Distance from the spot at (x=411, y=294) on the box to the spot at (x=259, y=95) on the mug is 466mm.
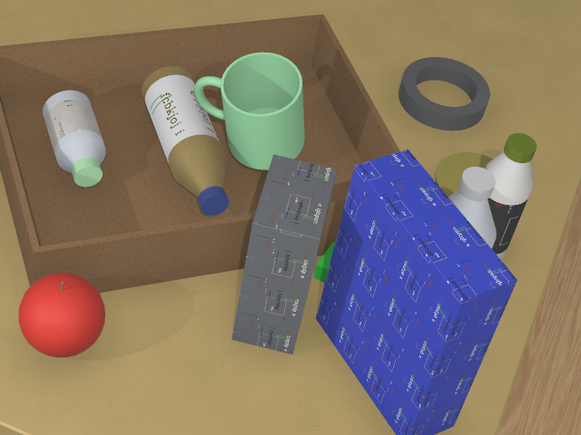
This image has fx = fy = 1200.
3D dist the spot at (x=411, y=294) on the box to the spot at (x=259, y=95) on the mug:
466mm.
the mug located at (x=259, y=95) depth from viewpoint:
1597mm.
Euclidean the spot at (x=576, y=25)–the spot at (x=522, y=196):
587mm.
